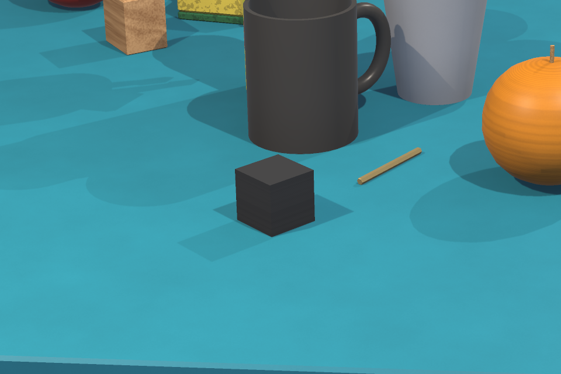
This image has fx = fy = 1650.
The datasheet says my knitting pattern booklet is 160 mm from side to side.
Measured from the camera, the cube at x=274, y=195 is 918 mm away.
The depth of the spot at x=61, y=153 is 1047 mm.
